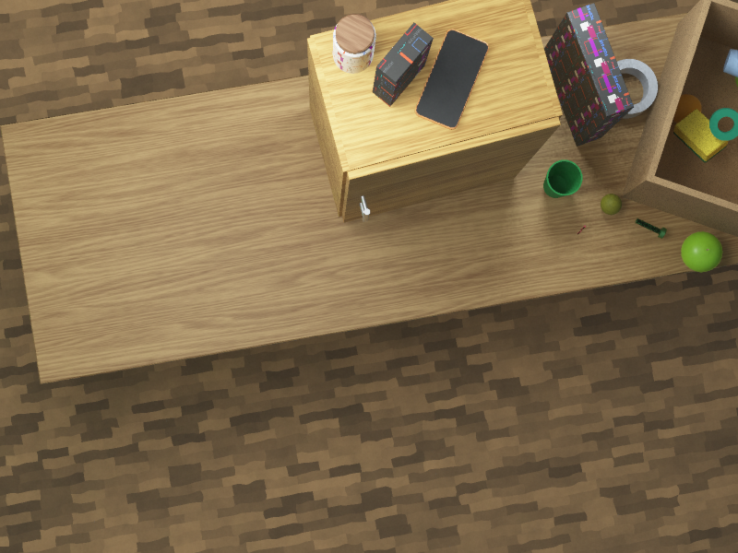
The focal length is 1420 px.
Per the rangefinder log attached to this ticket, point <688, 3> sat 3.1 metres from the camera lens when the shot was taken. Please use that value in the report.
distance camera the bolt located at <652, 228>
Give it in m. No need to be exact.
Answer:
2.5 metres.
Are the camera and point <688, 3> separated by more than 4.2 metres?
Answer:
Nope.
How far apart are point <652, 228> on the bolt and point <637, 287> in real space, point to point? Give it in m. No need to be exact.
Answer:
0.6 metres.
